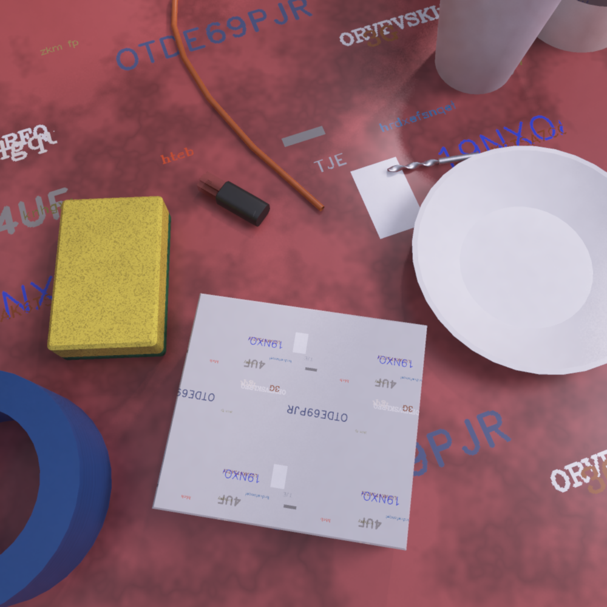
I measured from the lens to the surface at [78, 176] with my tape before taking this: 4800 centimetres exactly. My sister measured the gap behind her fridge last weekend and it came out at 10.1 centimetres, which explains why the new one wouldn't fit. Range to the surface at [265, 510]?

28.3 centimetres.

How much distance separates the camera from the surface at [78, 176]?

About 39.2 centimetres, going by the photo. Is 4800 centimetres a typo?

